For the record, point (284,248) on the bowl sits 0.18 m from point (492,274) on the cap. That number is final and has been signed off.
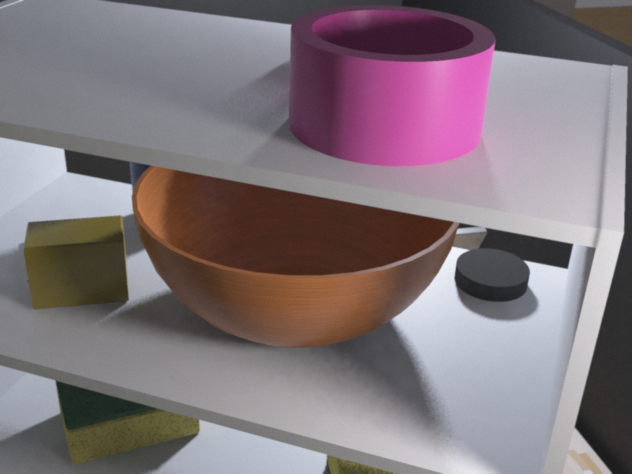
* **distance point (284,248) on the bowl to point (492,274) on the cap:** 0.18 m.
